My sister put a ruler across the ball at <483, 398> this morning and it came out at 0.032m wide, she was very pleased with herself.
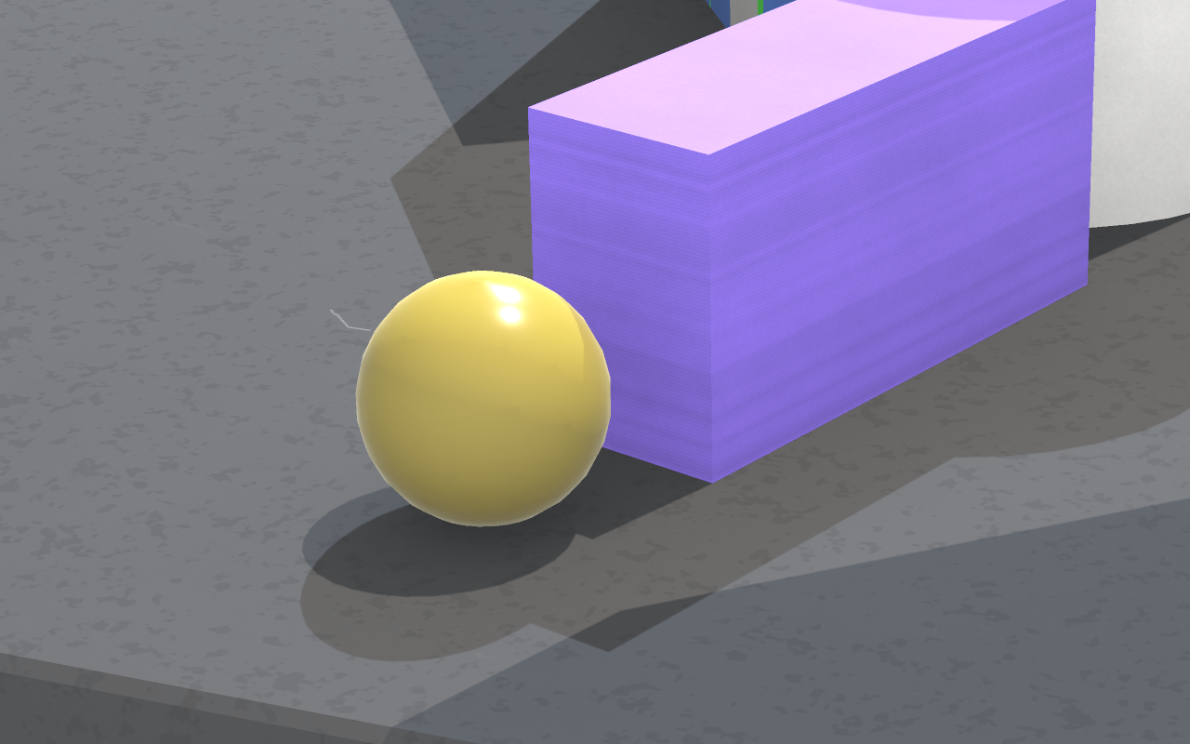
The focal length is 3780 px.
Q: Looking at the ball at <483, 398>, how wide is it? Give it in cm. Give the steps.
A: Real size ≈ 3.2 cm (as stated)
Answer: 3.2 cm
